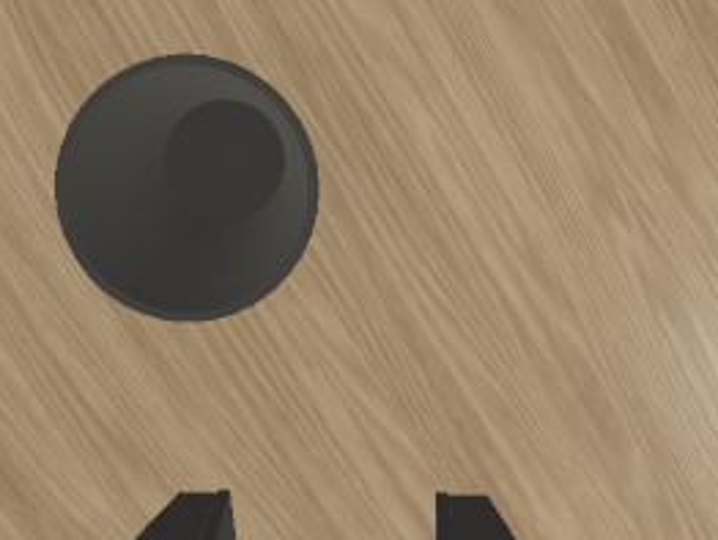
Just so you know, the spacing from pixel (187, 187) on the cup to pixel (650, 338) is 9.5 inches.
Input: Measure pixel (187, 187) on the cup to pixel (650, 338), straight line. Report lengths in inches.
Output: 9.5 inches
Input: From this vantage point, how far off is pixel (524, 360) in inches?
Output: 17.3 inches
